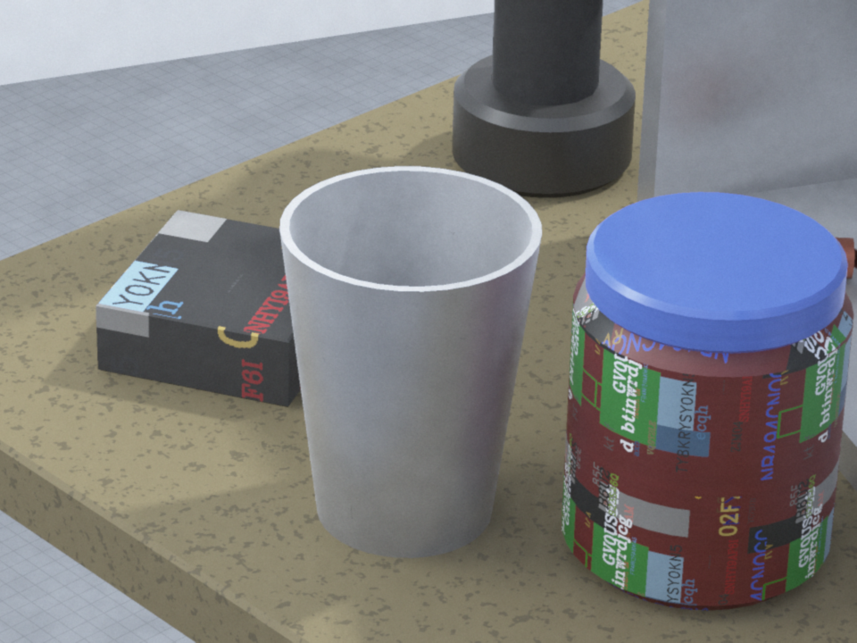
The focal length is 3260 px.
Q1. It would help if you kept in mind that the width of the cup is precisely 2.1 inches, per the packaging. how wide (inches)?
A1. 2.1 inches

